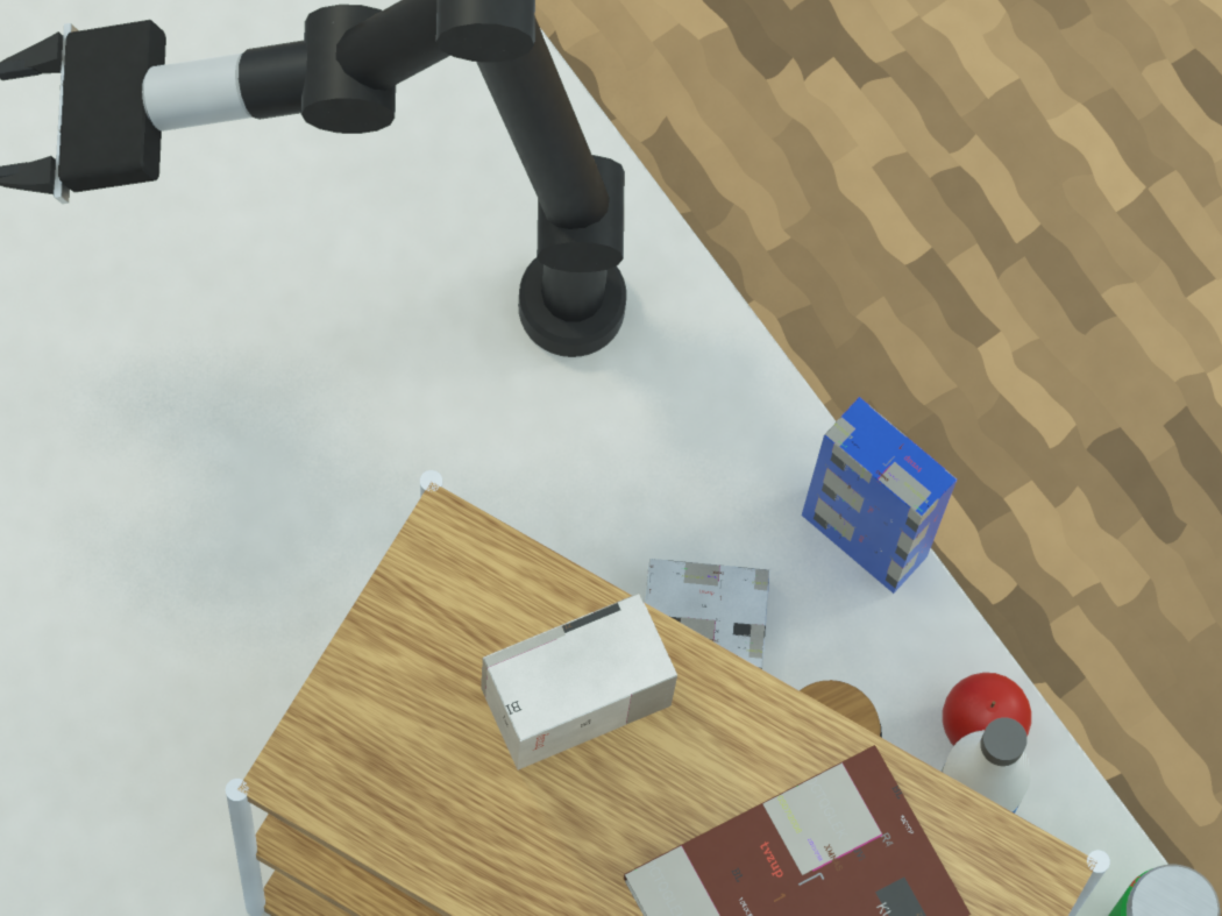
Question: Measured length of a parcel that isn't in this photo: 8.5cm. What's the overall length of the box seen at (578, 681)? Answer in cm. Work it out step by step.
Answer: Depth ≈ 278.9 cm
Edge pixels: (494, 716), (662, 645)
Size in pixels = √((662 - 494)² + (716 - 645)²) = 182 px
Focal length ≈ 4390 px
Actual size = depth · size in pixels / focal length = 278.9 · 182 / 4390 = 11.6 cm
